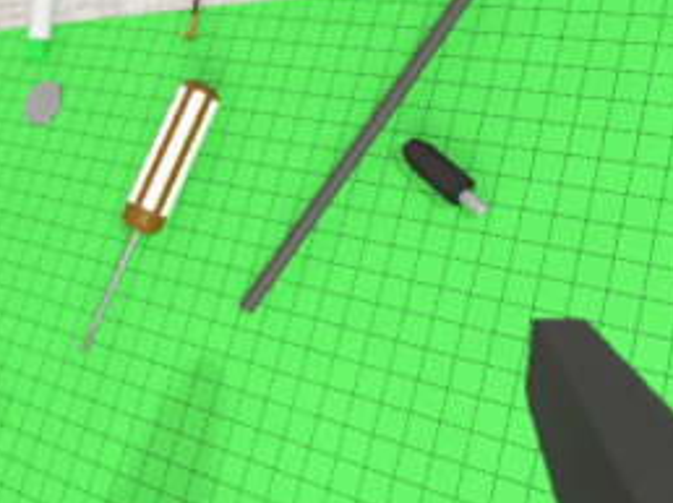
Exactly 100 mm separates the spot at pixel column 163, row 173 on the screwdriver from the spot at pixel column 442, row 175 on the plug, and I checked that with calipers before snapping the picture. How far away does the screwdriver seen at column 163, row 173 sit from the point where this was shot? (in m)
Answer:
about 0.294m
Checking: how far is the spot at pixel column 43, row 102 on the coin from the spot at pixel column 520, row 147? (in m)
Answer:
about 0.2m
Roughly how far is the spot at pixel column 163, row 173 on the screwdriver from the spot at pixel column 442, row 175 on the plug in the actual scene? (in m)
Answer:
0.1m
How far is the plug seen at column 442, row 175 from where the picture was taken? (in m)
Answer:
about 0.256m
